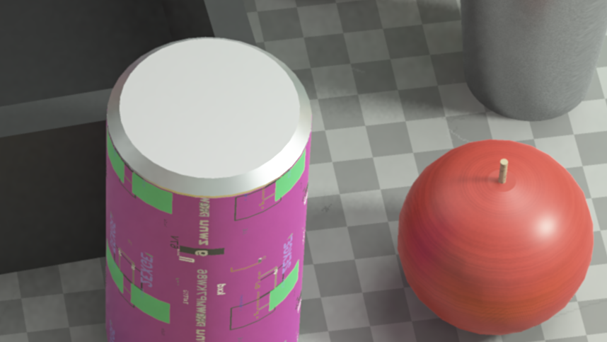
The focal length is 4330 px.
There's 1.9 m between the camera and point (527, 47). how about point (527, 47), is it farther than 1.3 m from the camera Yes.
